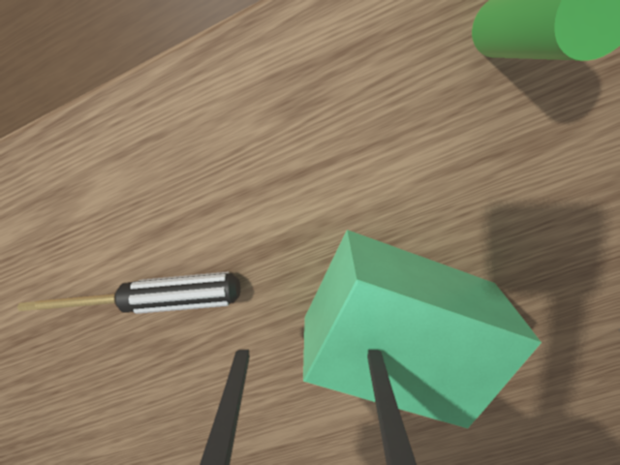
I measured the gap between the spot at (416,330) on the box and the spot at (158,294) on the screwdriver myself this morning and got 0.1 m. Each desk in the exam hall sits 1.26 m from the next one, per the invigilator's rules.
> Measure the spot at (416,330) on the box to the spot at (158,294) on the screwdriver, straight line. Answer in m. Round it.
0.1 m
